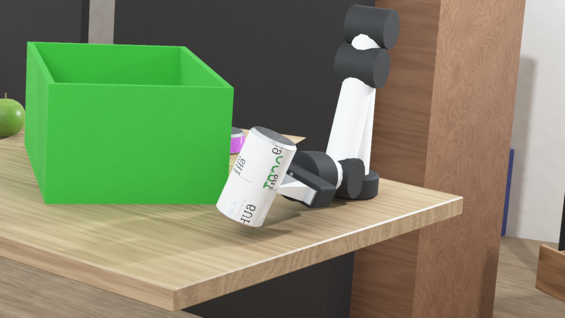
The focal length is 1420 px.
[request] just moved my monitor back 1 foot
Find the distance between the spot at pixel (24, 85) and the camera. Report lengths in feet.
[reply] 14.3
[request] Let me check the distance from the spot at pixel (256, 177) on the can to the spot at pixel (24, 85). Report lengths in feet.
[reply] 8.6
